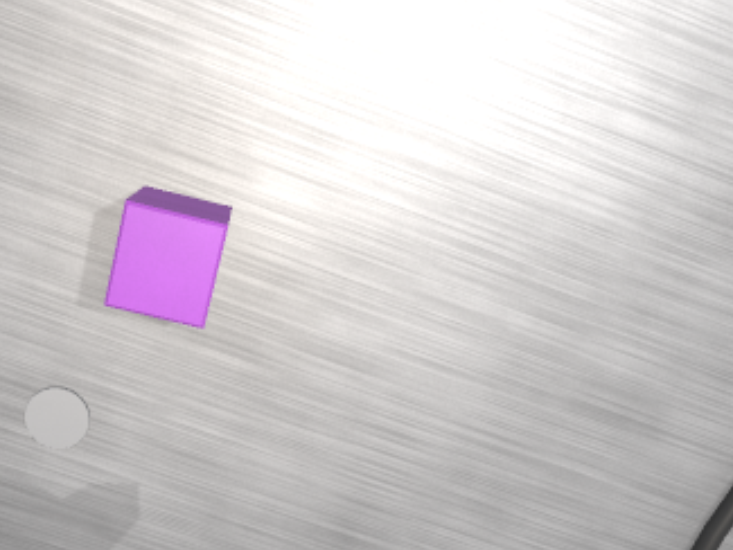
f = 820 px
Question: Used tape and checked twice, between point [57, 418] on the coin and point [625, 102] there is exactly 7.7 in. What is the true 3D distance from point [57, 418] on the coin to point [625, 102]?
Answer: 7.7 in

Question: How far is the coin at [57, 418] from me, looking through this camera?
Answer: around 9.7 in

